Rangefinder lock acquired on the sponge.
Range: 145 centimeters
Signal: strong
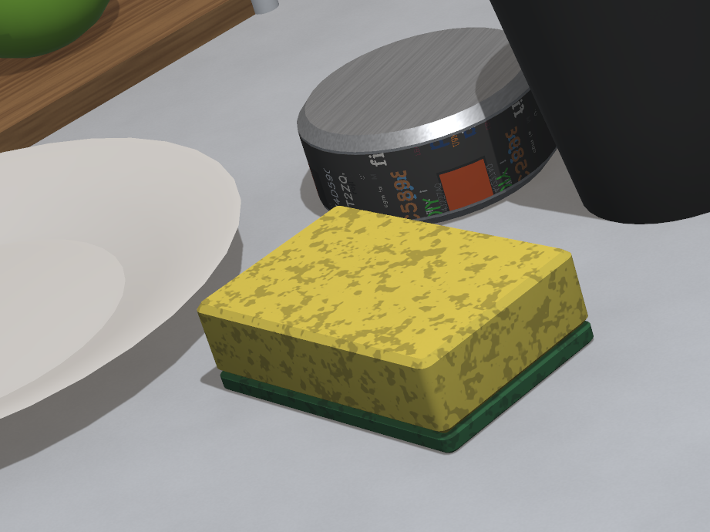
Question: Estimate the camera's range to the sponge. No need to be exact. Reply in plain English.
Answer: The camera is 145 centimeters from the sponge.

